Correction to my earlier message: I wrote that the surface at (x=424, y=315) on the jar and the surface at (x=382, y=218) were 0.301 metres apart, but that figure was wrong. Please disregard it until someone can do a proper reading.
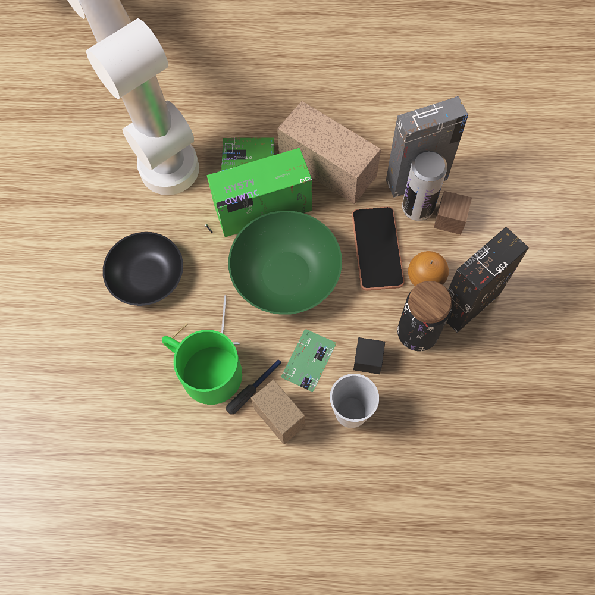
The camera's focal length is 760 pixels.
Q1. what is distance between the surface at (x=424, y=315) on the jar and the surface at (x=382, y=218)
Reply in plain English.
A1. Estimated: 0.255 metres.

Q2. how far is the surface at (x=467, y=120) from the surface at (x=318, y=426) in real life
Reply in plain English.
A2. Around 0.594 metres, point to point.

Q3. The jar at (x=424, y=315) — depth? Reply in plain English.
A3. Roughly 1.033 metres from the viewpoint.

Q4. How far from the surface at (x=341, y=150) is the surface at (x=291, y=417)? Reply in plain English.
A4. The distance is about 0.429 metres.

